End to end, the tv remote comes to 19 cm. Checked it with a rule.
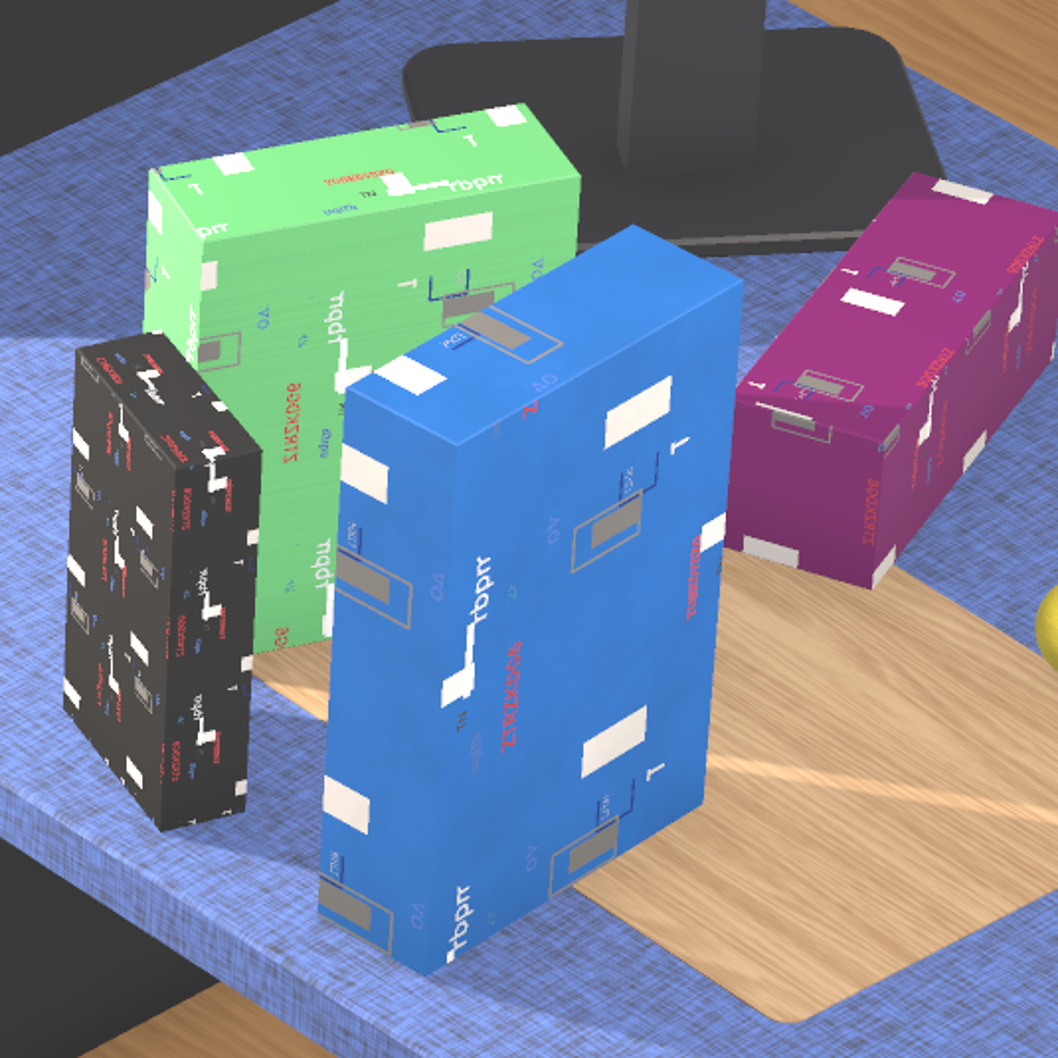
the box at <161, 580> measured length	19 cm.
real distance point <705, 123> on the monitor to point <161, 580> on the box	54 cm.
